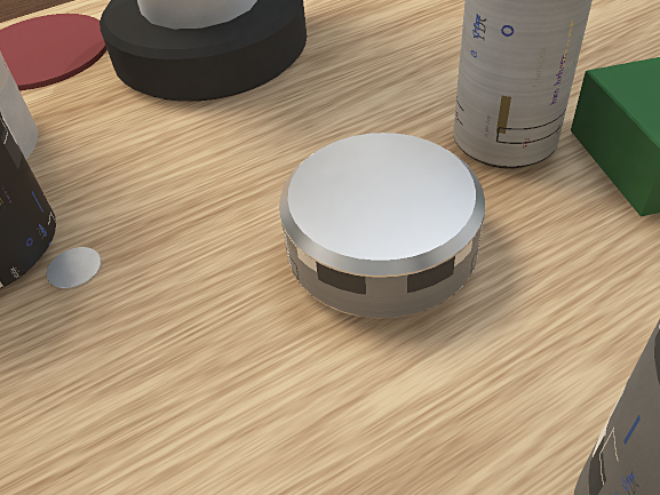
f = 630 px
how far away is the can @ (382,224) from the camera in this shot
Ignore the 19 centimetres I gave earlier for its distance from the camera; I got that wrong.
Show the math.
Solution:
Actual span ~ 7.9 cm
Endpoints: (283, 225), (482, 225)
Span in pixels = 482 - 283 = 199 px
Depth = focal length * actual span / span in pixels = 630 * 7.9 / 199 = 25.0 cm
